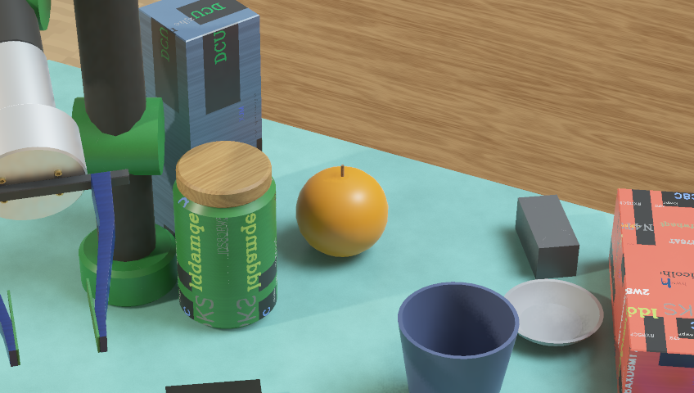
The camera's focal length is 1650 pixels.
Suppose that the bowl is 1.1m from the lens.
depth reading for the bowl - 1.1m
